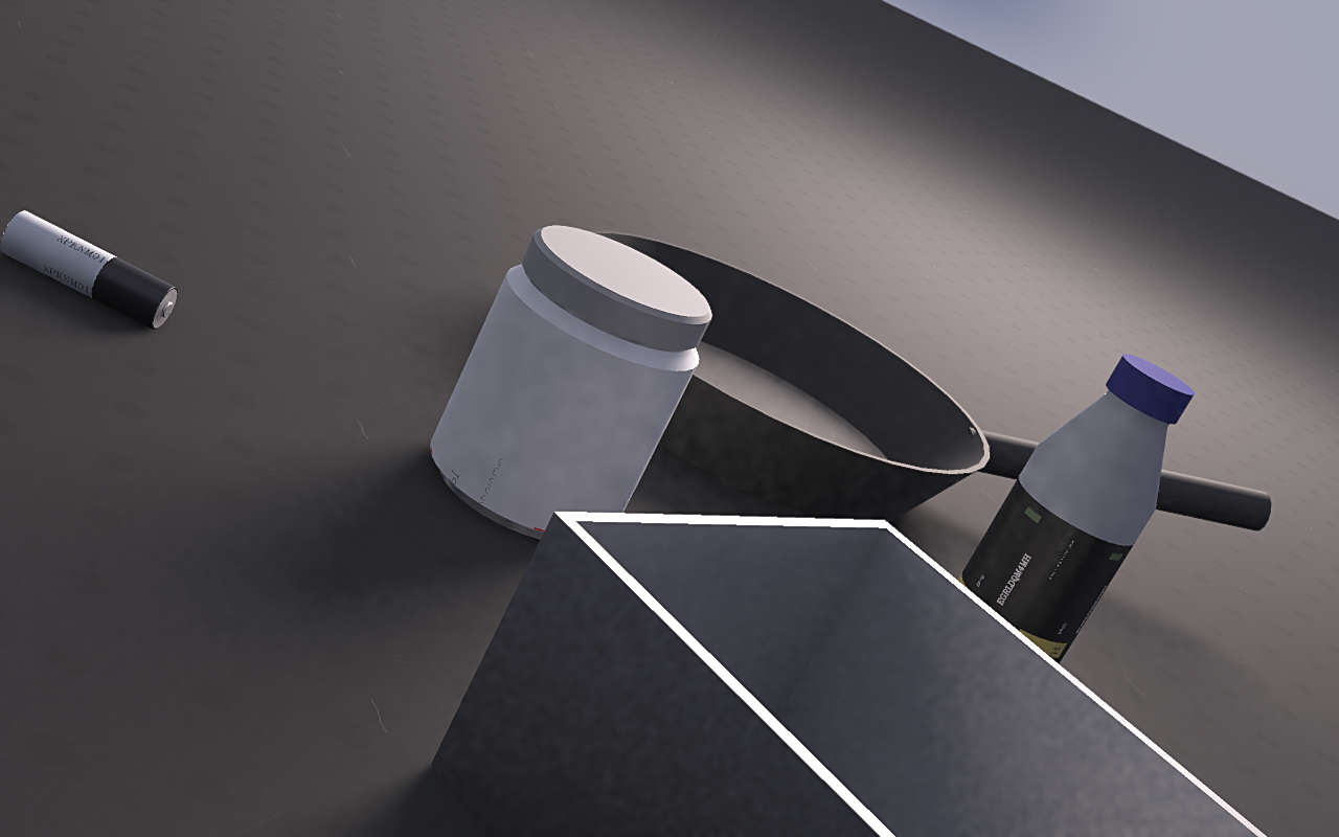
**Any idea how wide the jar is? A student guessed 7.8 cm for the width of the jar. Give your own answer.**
approx. 7.7 cm

